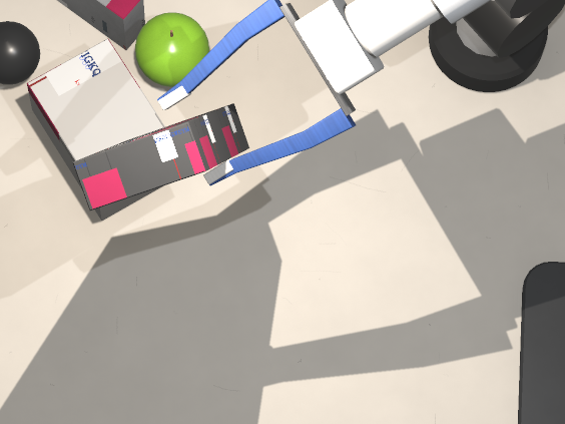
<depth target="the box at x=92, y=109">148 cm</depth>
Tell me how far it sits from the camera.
It's 148 cm, as stated.

